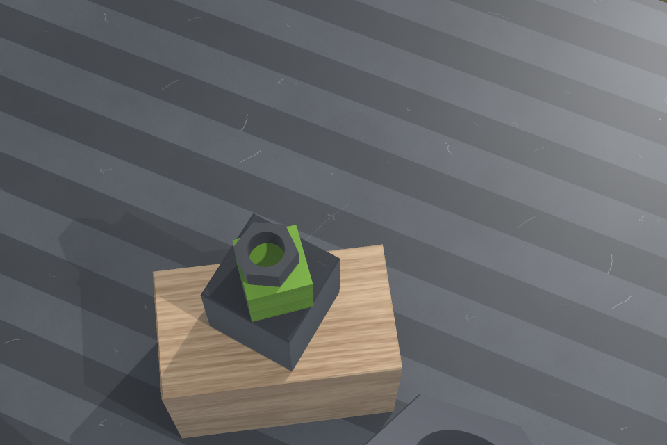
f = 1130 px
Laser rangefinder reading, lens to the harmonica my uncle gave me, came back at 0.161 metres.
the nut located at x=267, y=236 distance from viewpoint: 0.391 metres
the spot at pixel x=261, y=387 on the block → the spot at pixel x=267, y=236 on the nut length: 0.077 metres
